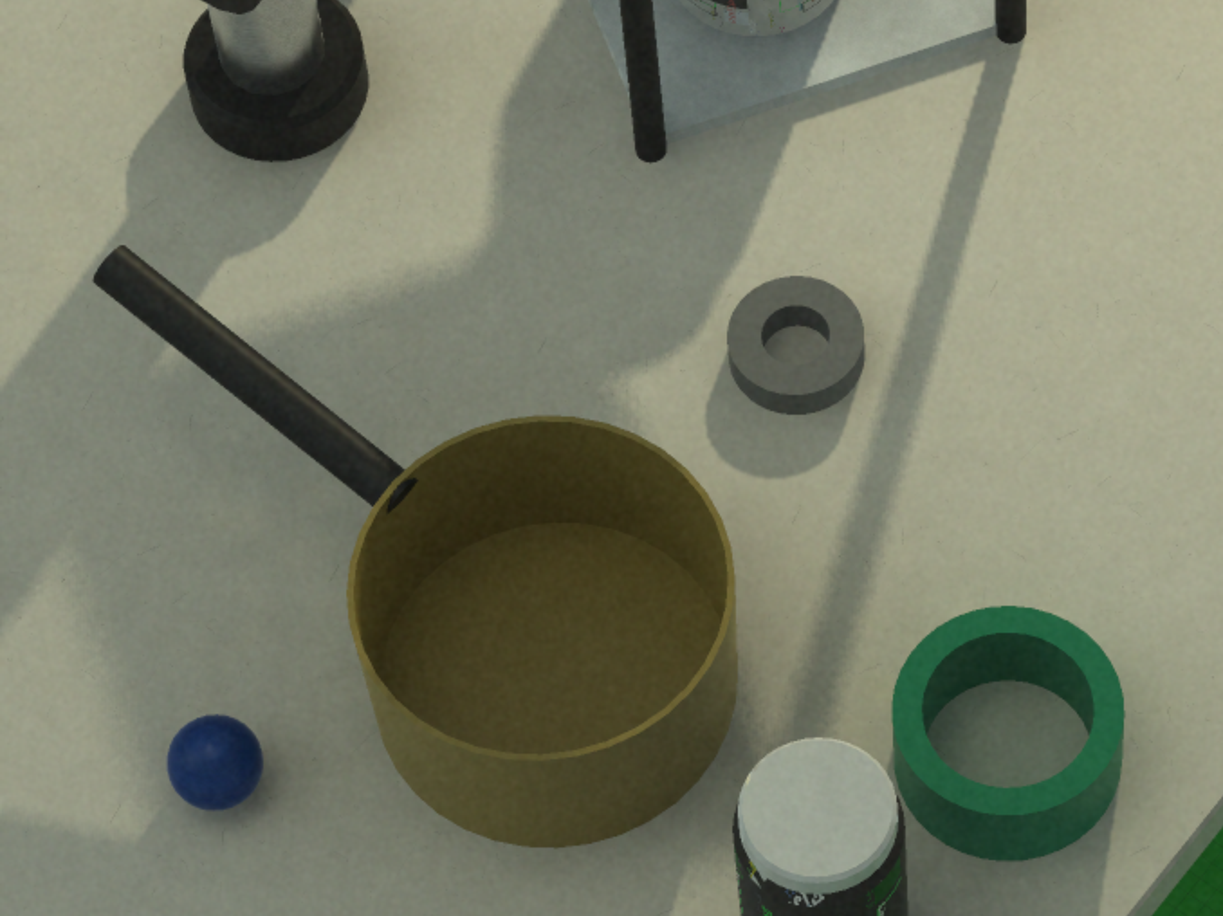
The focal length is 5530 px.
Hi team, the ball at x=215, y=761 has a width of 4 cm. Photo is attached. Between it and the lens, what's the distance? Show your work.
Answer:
Physical size = 4.0 cm (given)
Edge pixels: (166, 762), (262, 762)
Size in the image = 262 - 166 = 96 px
Distance = focal length * physical size / size in the image = 5530 * 4.0 / 96 = 230.4 cm
